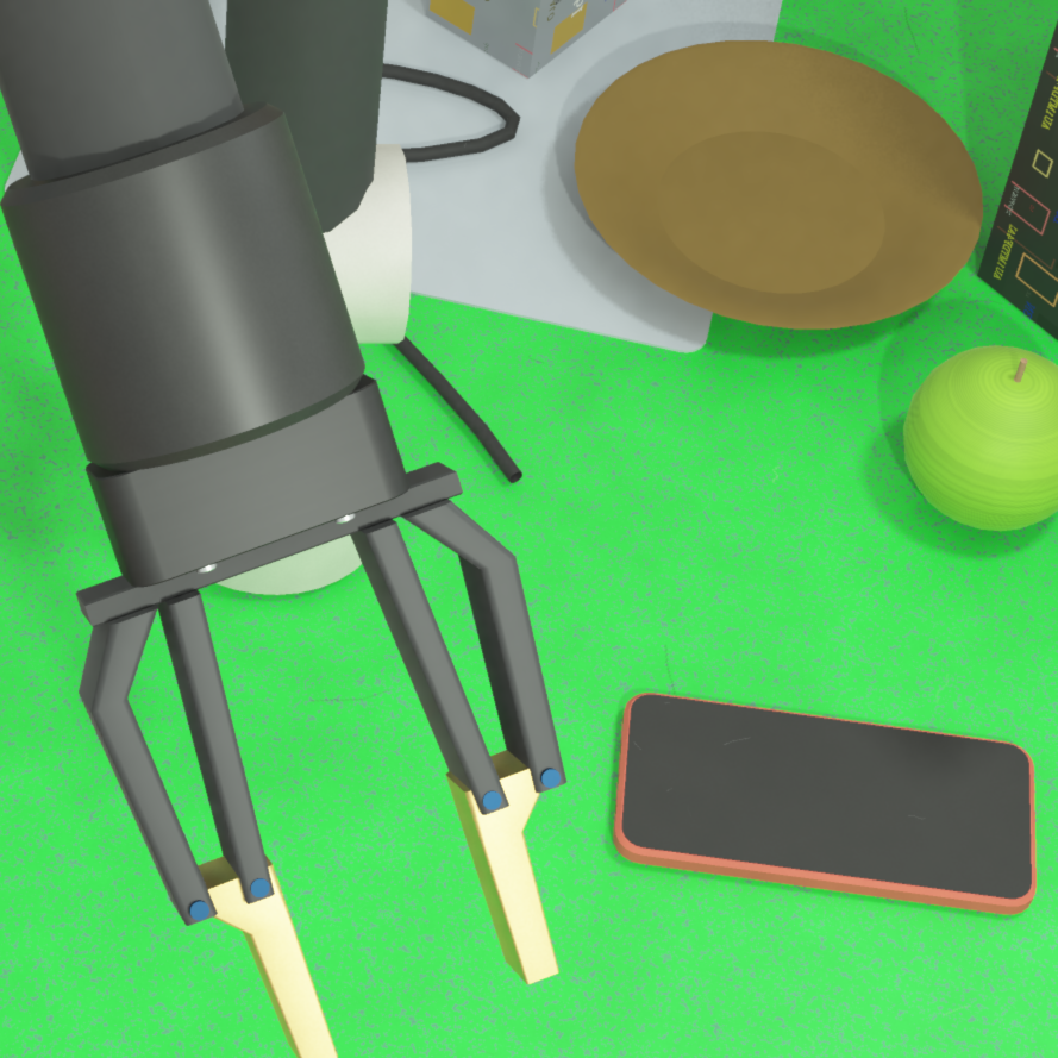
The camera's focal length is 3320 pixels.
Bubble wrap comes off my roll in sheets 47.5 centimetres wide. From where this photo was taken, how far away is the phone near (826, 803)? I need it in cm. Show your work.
Physical span ≈ 14.2 cm
Edge pixels: (618, 774), (1034, 832)
Span in the image = √((1034 − 618)² + (832 − 774)²) = 420 px
Depth = focal length × physical span ÷ span in the image = 3320 × 14.2 ÷ 420 = 112.2 cm
